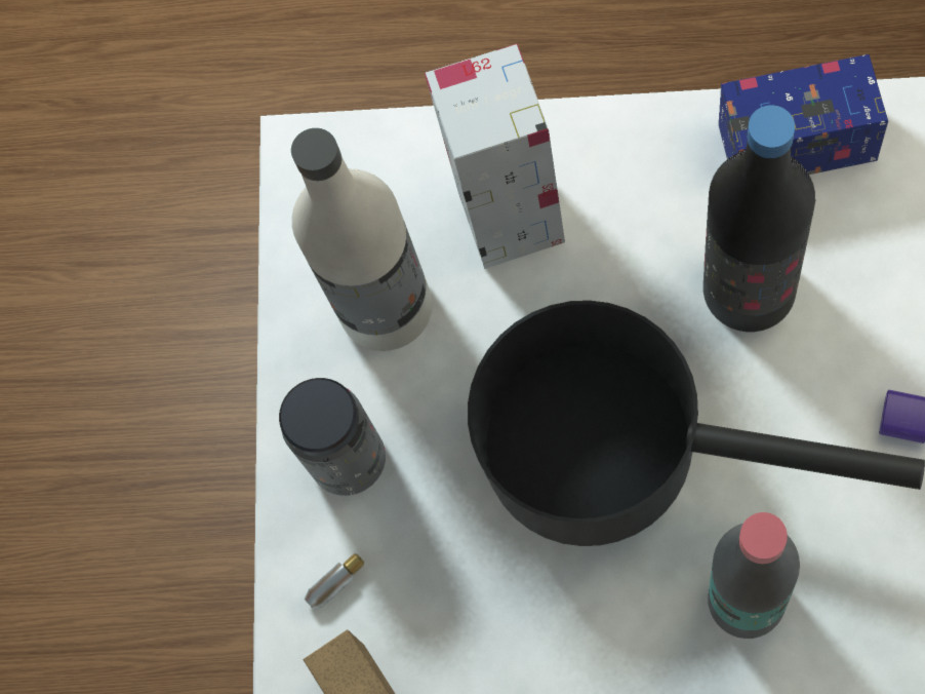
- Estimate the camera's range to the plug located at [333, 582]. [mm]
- 1303 millimetres.
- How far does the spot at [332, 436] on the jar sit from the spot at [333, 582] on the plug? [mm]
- 141 millimetres.
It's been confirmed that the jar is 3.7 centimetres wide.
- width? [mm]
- 37 millimetres.
